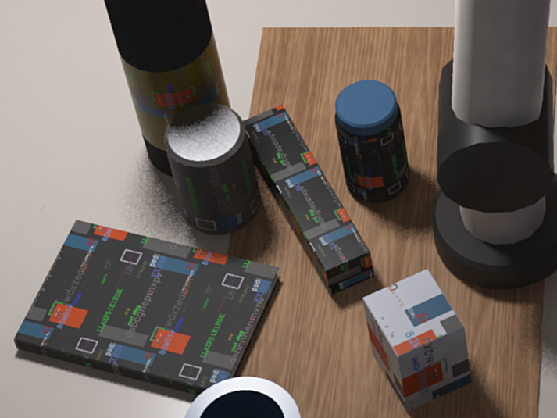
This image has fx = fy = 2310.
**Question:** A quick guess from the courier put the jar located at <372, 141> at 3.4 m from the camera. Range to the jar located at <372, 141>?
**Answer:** approximately 2.07 m

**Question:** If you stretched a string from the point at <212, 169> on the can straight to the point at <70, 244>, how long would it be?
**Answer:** approximately 0.17 m

